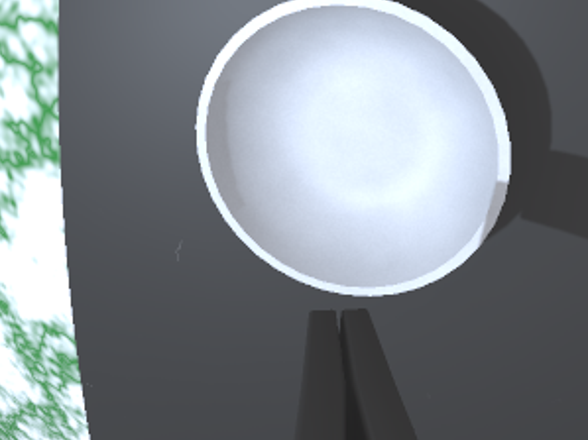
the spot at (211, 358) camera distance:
23.7 cm
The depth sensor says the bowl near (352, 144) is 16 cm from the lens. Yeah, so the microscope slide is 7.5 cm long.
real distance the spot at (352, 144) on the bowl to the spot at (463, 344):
8.4 cm
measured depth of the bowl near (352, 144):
16 cm
